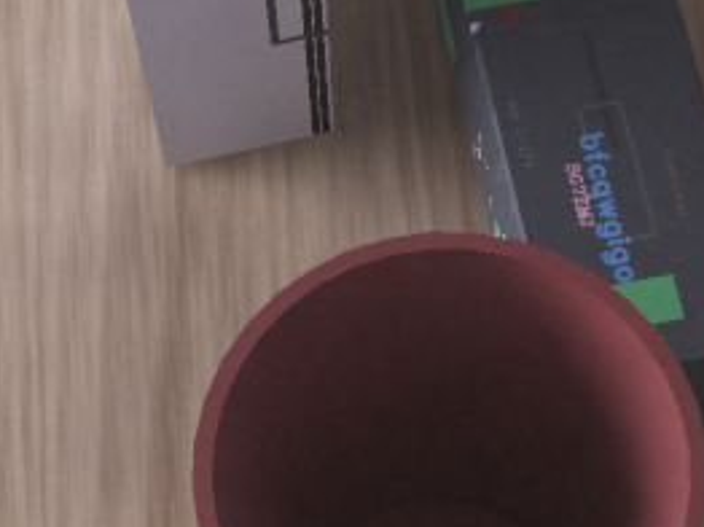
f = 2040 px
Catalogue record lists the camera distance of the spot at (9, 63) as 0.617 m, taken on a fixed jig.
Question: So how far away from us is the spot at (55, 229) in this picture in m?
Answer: 0.594 m.

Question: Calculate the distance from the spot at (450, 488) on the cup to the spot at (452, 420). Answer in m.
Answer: 0.039 m.

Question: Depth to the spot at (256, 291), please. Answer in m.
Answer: 0.584 m.

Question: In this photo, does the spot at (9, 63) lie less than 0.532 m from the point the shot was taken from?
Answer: Nope.

